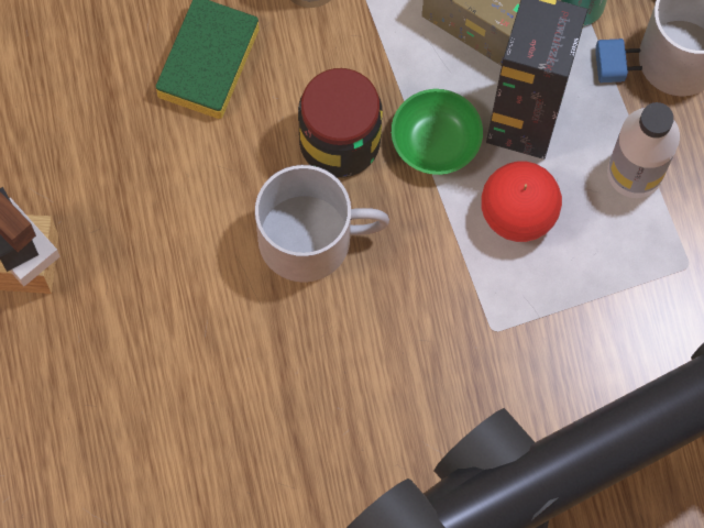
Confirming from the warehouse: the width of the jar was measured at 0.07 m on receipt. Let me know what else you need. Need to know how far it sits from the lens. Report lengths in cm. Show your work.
Physical size = 7.0 cm (as stated)
Edges: (298, 123), (381, 123)
Size in the image = 381 - 298 = 83 px
Focal length ≈ 2070 px
Distance from the camera = focal length · physical size / size in the image = 2070 · 7.0 / 83 = 174.6 cm
